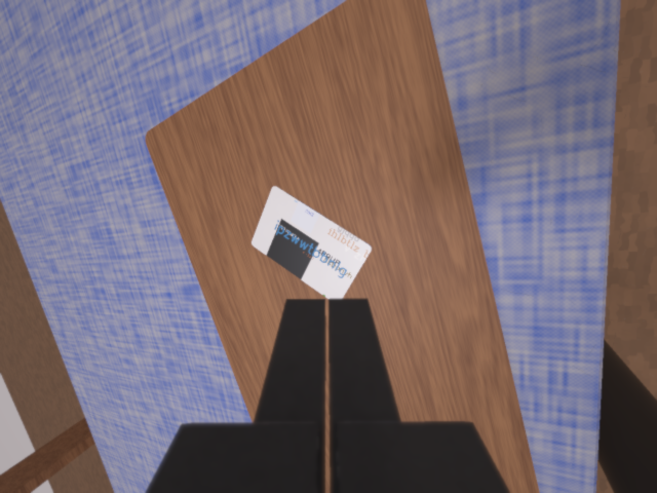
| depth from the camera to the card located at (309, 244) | 21 centimetres |
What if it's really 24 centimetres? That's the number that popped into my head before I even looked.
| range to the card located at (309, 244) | 21 centimetres |
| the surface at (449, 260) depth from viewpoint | 17 centimetres |
